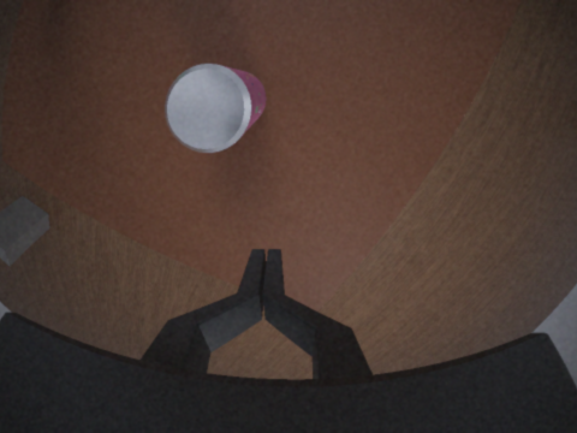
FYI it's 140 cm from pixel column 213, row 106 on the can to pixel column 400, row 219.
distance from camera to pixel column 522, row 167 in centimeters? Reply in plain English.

Pixel column 522, row 167 sits 117.2 cm from the camera.

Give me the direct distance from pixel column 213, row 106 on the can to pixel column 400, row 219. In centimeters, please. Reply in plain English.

The vector from pixel column 213, row 106 on the can to pixel column 400, row 219 has a length of 140 cm.

